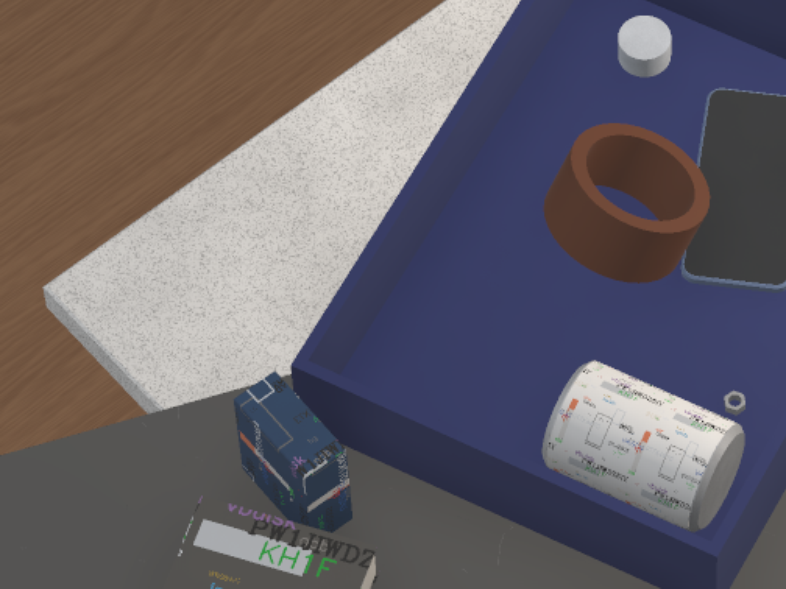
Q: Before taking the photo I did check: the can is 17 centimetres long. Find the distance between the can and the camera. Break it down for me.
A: Physical span = 17.0 cm, as given
Opposite edges: (556, 407), (730, 484)
Span in pixels = sqrt((730 - 556)^2 + (484 - 407)^2) = 190 px
Focal length: about 5270 px
Distance = focal length * physical span / span in pixels = 5270 * 17.0 / 190 = 471.5 cm
